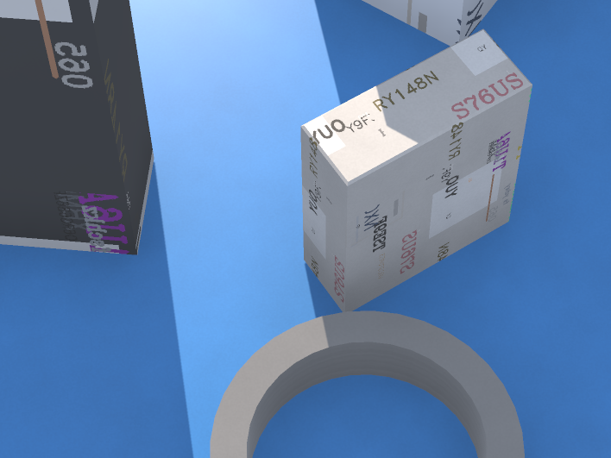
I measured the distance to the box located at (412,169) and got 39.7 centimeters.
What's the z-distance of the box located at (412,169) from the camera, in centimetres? 39.7 cm
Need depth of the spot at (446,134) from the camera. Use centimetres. ~39.3 cm
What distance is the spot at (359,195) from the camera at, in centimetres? ~39.2 cm
